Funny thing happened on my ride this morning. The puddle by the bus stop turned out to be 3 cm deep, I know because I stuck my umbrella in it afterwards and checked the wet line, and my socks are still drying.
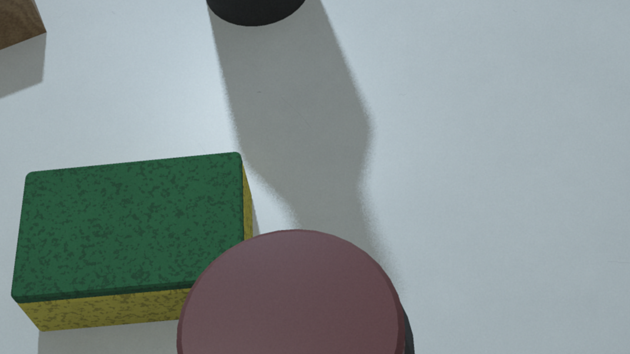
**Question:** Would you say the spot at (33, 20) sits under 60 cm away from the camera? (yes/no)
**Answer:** yes

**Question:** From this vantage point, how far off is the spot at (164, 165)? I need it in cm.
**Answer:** 41.9 cm

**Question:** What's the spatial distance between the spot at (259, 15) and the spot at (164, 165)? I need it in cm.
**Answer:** 12.2 cm

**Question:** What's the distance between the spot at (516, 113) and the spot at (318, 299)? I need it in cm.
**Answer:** 21.7 cm

